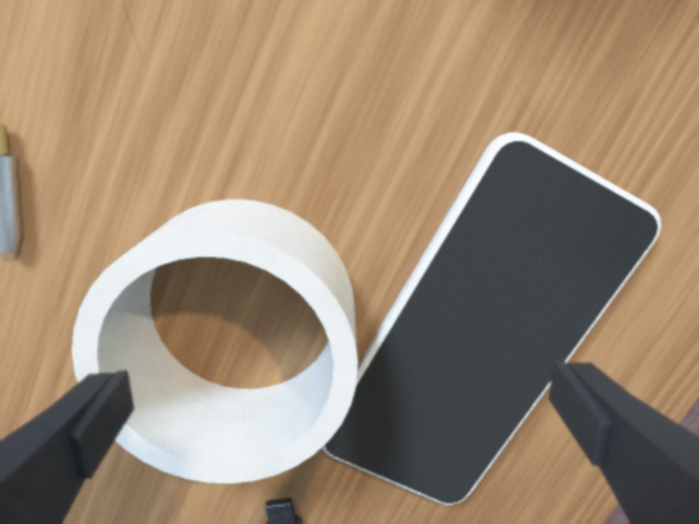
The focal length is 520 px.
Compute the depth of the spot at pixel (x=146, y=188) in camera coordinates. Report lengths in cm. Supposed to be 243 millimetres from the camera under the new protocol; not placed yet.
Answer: approximately 19.6 centimeters
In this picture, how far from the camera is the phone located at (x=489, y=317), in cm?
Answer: approximately 20.6 centimeters
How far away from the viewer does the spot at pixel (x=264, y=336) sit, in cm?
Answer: approximately 21.6 centimeters
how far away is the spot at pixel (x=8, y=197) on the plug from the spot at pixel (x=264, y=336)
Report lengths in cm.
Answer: approximately 10.8 centimeters
